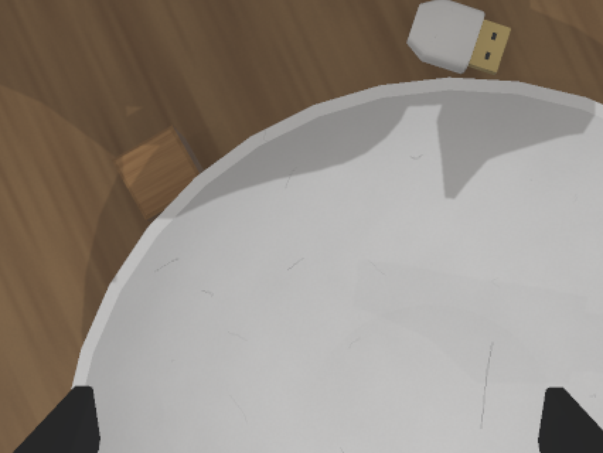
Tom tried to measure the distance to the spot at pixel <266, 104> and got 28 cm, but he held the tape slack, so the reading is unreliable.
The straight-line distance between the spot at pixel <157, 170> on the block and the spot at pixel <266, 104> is 4 cm.
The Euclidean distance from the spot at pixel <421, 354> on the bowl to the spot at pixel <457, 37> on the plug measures 9 cm.
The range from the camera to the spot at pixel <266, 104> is 21 cm.
